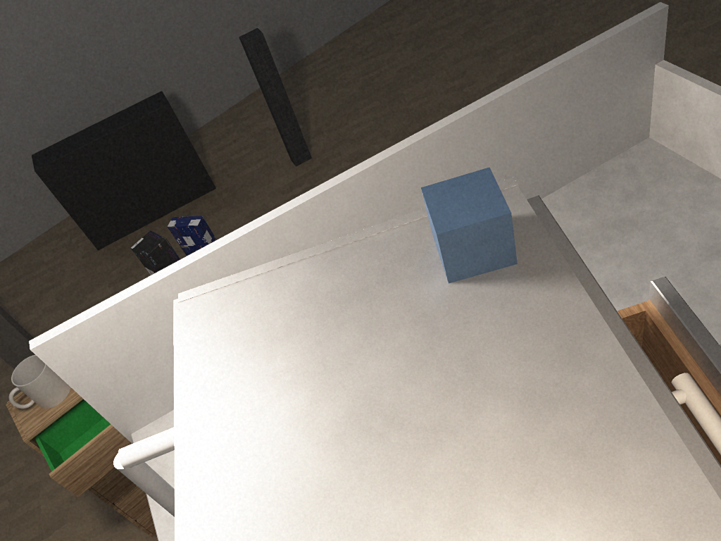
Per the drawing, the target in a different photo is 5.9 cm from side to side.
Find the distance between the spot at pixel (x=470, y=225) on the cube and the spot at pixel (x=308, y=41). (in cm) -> 377.2
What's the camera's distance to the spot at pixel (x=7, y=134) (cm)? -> 301.7
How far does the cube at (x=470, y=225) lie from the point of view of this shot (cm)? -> 33.7
